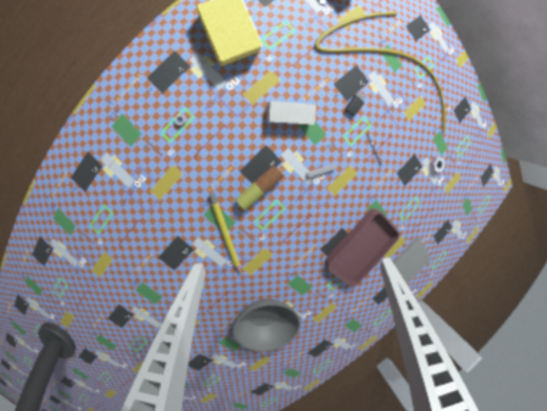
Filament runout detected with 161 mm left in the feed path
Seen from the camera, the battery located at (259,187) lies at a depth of 344 mm.
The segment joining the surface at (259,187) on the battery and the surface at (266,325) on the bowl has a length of 259 mm.
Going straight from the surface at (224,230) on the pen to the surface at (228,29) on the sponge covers 266 mm.
